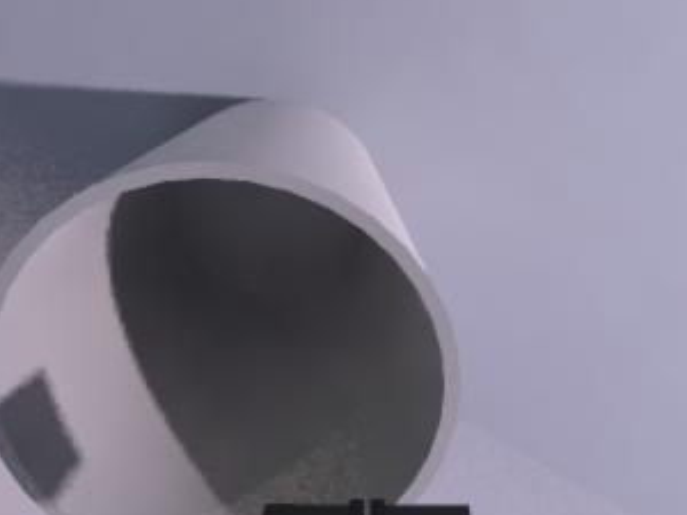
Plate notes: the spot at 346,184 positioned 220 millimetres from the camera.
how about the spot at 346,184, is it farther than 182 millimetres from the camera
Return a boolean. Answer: True
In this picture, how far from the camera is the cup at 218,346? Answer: ~323 millimetres
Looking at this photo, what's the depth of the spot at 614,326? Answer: ~364 millimetres
